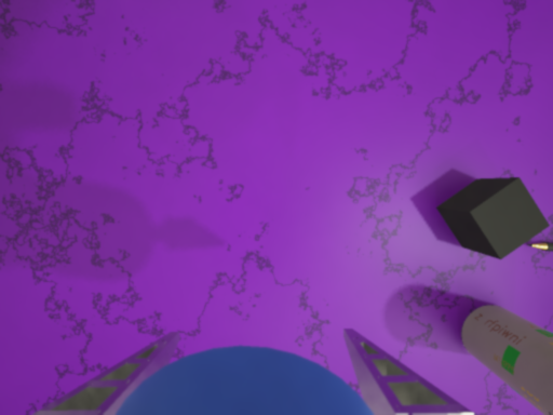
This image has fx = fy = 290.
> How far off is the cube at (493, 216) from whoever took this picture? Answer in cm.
approx. 22.4 centimeters
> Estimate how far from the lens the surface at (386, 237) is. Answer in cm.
approx. 27 centimeters
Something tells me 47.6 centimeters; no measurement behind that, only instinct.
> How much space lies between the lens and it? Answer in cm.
approx. 27 centimeters
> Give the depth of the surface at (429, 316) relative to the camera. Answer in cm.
approx. 27.6 centimeters
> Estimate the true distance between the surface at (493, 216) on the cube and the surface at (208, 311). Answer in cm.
approx. 24.7 centimeters
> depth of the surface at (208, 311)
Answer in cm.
approx. 27 centimeters
